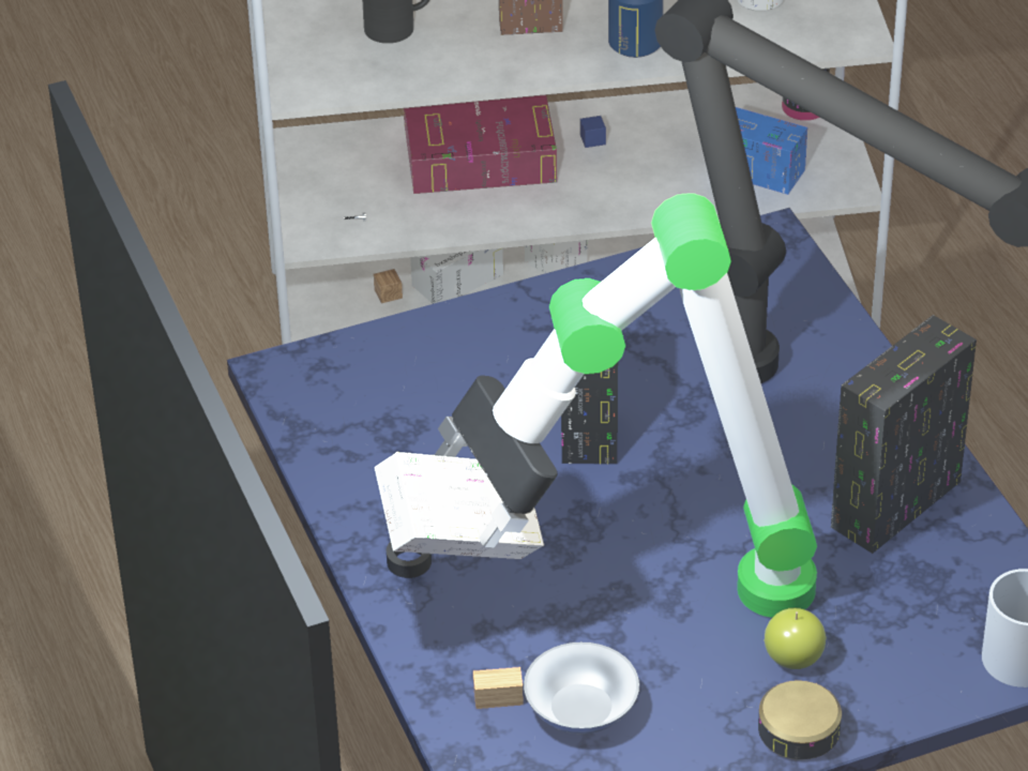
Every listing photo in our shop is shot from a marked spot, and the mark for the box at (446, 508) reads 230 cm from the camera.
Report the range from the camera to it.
230 cm.
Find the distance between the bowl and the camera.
237 cm.
